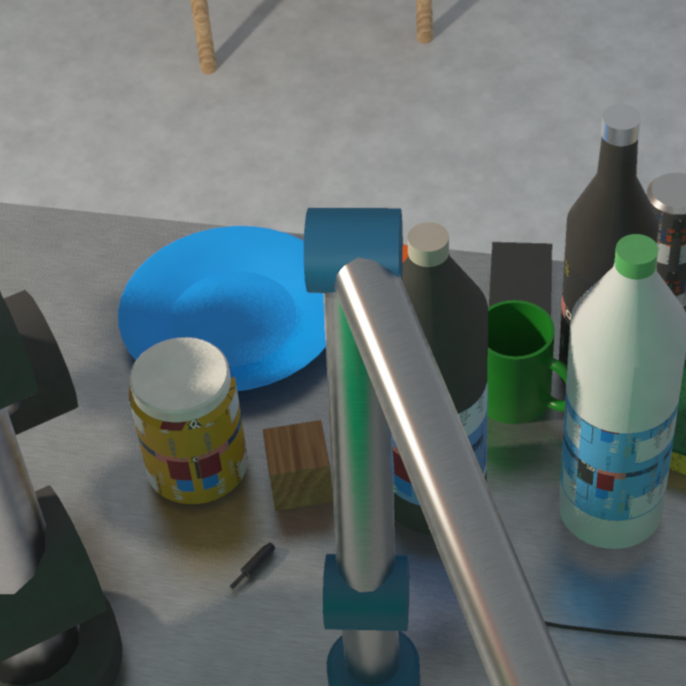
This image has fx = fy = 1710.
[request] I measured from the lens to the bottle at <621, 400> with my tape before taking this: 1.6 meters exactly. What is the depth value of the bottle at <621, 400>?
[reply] 1.6 meters
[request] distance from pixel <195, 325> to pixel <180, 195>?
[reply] 1.5 meters
